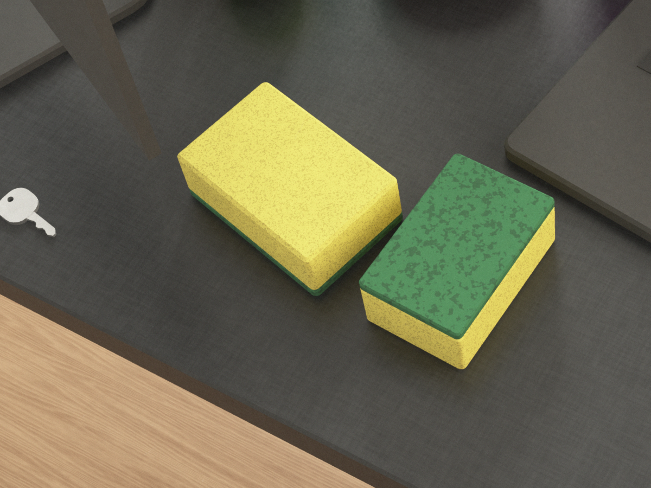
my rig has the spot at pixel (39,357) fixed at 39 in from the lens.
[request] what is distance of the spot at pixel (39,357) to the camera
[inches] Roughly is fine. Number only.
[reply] 39
